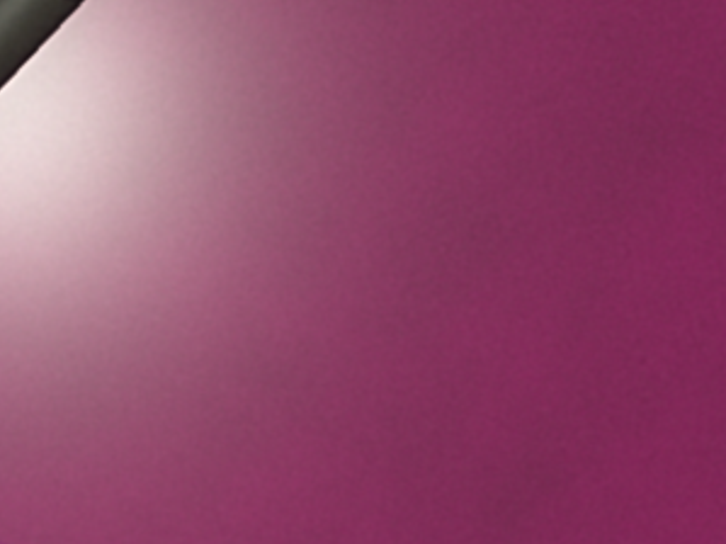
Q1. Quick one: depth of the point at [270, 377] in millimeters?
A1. 262 millimetres

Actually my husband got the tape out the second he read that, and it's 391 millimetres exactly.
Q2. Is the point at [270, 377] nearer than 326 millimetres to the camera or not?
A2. no

